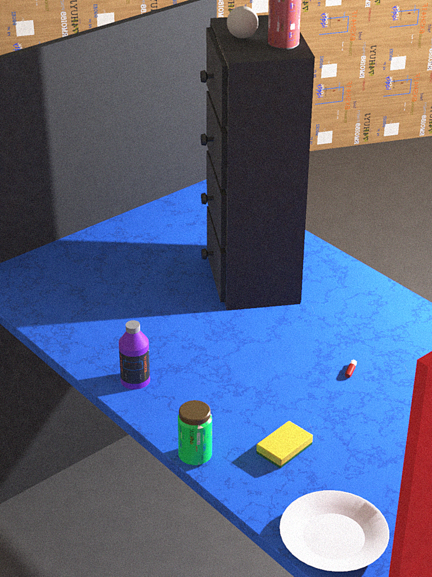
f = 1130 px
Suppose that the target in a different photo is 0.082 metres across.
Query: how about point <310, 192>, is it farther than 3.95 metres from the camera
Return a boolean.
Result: True
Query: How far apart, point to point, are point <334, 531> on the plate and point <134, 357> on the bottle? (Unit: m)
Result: 0.57 metres.
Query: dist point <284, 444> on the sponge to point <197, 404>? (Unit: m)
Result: 0.2 metres.
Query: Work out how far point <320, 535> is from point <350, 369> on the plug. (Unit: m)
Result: 0.48 metres.
